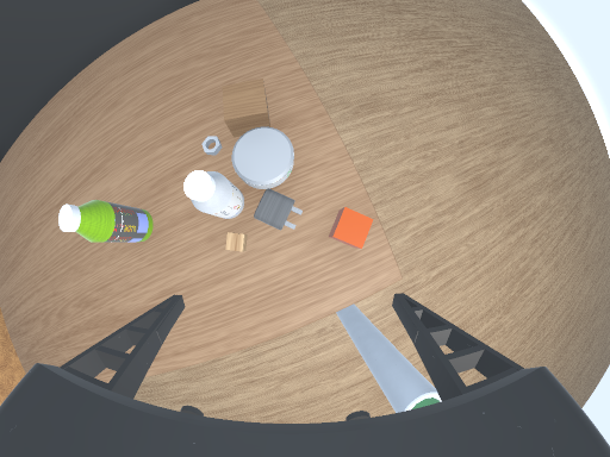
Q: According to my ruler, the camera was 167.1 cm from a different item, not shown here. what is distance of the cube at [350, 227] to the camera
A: approximately 30.7 cm
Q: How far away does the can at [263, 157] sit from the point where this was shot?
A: approximately 31.2 cm
